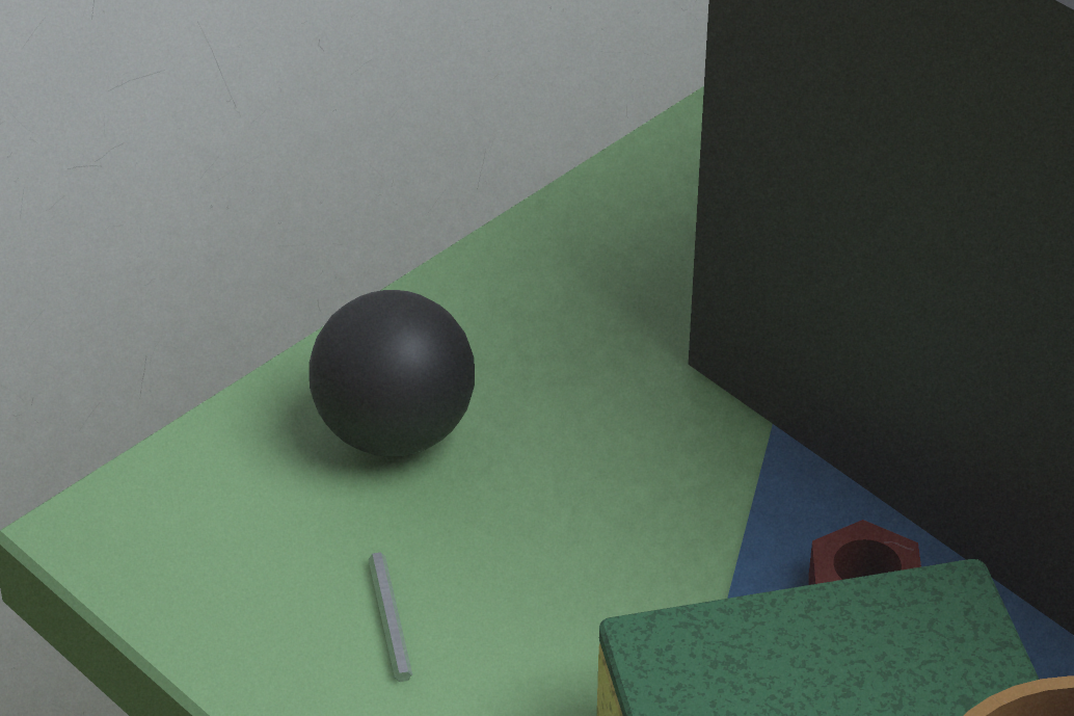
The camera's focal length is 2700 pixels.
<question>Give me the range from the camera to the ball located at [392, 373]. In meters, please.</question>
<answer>Maybe 0.674 metres.</answer>
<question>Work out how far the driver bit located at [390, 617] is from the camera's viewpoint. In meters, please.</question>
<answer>Somewhere near 0.656 metres.</answer>
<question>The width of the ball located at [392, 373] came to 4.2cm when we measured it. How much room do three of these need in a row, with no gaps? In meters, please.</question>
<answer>That would be 0.126 metres.</answer>
